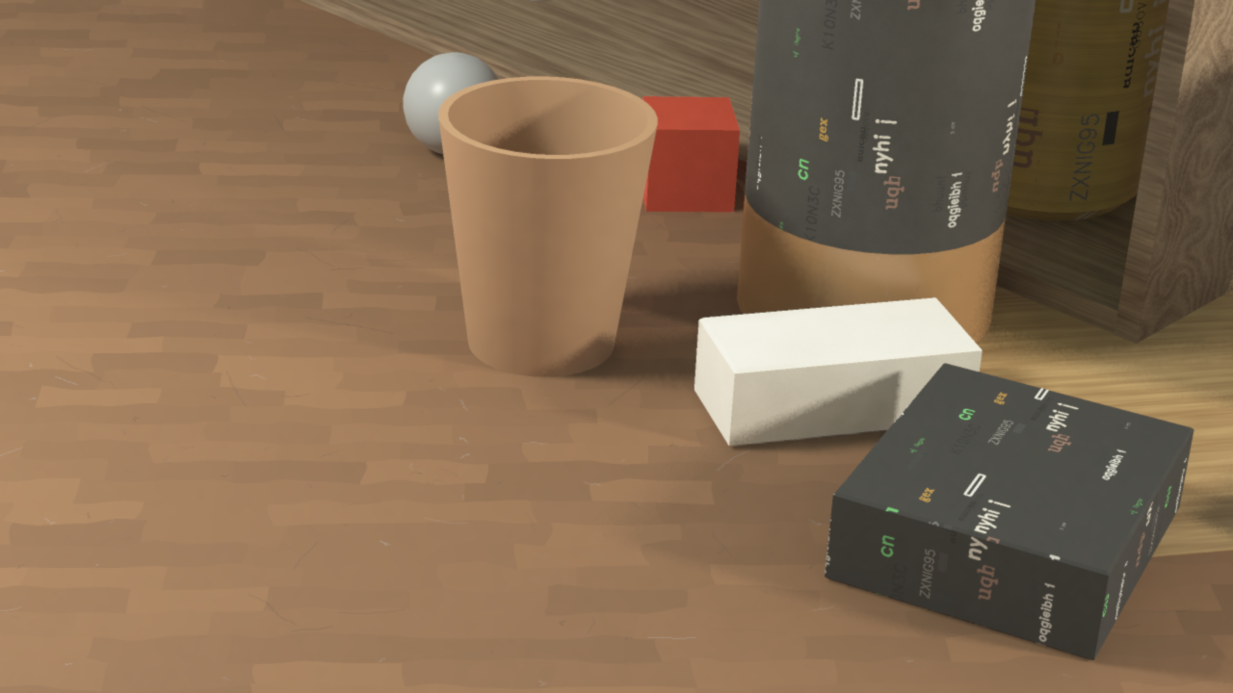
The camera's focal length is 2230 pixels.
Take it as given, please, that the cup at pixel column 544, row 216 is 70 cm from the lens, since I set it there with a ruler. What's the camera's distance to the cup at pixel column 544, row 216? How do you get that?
Distance from the camera ≈ 70.0 cm (given)
There's nothing to calculate: the depth is 70.0 cm.
